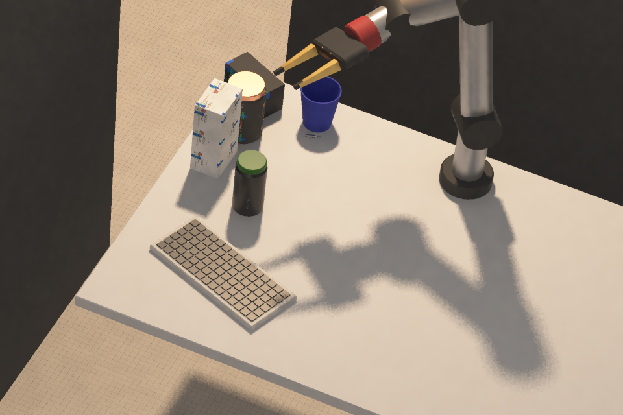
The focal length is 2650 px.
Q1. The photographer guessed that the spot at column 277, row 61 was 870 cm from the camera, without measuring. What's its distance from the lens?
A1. It's about 704 cm away.

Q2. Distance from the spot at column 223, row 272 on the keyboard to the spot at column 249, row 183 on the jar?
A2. Somewhere around 20 cm.

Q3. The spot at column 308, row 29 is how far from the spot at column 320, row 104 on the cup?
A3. approx 56 cm

